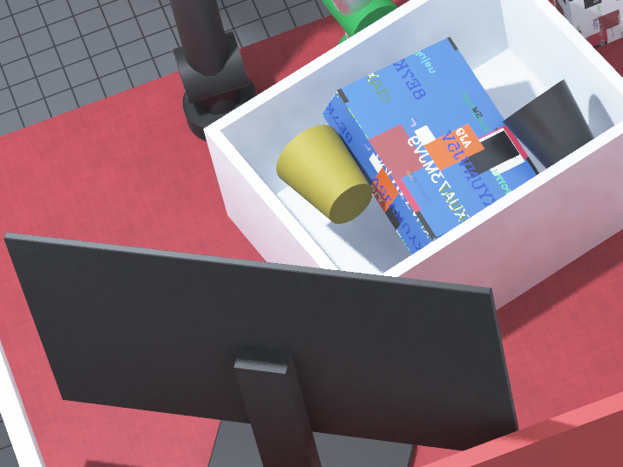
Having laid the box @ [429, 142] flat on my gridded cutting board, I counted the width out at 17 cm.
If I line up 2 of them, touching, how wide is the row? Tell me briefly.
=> Going by the figure you gave, it's 34 cm.
